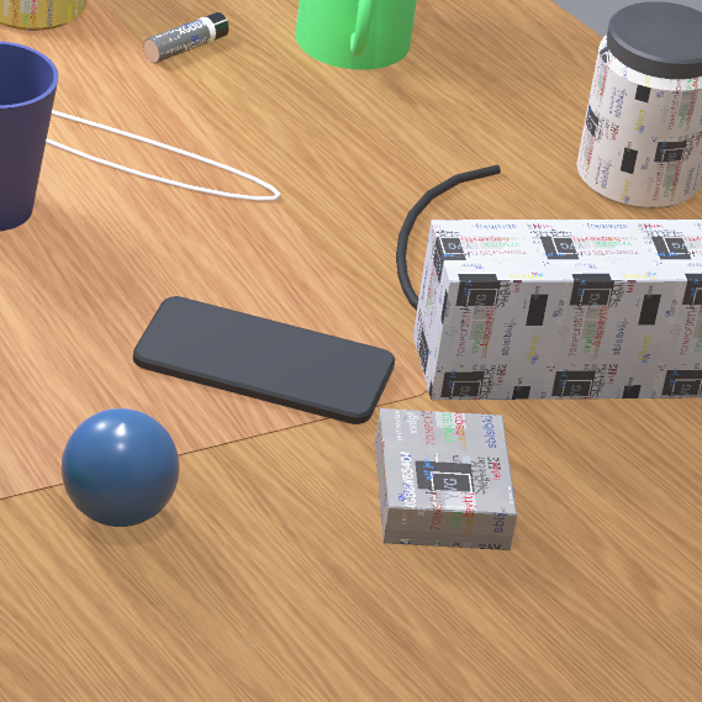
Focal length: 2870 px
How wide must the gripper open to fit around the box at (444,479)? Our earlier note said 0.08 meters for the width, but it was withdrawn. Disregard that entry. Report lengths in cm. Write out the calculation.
Depth ≈ 163.2 cm
Opposite edges: (378, 475), (511, 483)
Size in the image = √((511 - 378)² + (483 - 475)²) = 133 px
Actual size = depth · size in the image / focal length = 163.2 · 133 / 2870 = 7.6 cm
